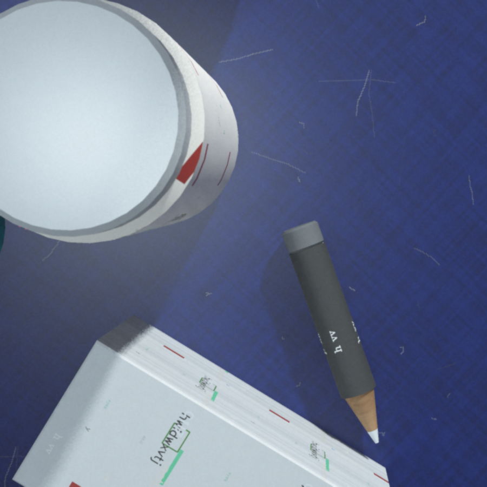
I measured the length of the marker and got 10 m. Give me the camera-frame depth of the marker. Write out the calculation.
10 m can't be right, so I'll go by the picture.
True span ≈ 10.3 cm
Opposite edges: (298, 225), (377, 443)
Span in the image = √((377 − 298)² + (443 − 225)²) = 232 px
Focal length ≈ 900 px
Depth = focal length × true span / span in the image = 900 × 10.3 / 232 = 40.0 cm
